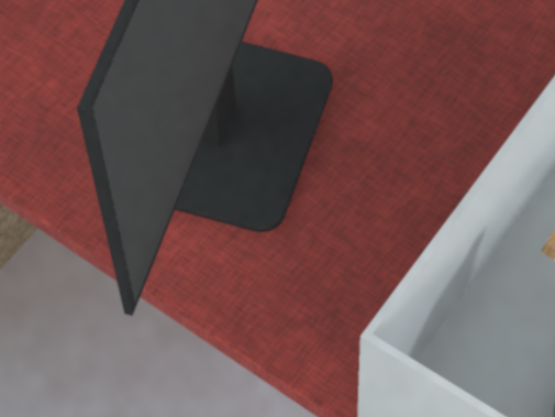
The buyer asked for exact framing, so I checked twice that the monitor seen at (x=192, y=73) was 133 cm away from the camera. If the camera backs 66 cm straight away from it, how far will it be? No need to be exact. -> 199 cm
